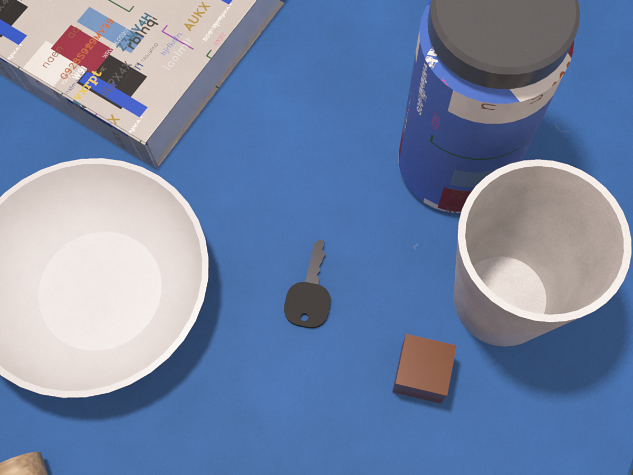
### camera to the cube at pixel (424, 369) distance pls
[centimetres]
40.2

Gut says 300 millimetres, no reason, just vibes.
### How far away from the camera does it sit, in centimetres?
40.2

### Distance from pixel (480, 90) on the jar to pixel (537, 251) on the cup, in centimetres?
11.9

